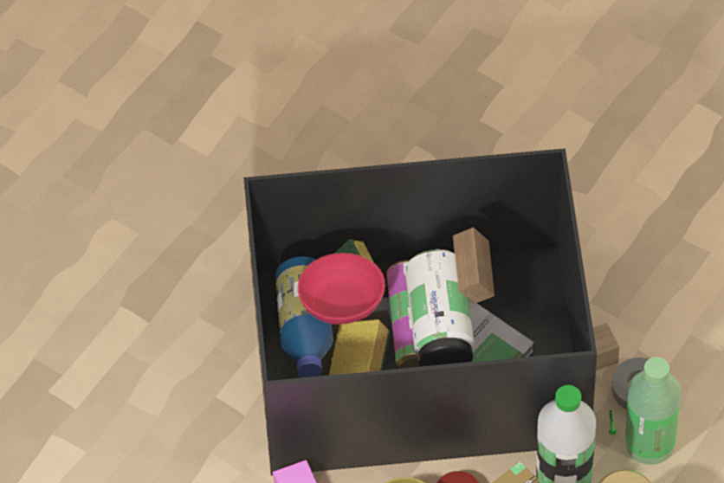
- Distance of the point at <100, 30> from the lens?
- about 4.97 m
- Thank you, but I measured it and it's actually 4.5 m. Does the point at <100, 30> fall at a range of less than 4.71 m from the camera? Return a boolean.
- true
